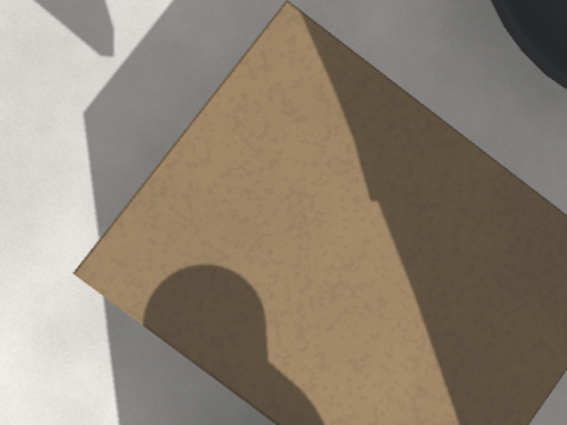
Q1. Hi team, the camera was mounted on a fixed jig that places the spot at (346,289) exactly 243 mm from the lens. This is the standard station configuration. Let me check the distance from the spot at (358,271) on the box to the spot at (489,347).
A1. approximately 37 mm

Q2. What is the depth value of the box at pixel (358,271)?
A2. approximately 243 mm

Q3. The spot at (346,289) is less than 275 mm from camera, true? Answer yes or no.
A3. yes

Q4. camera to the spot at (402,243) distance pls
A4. approximately 245 mm

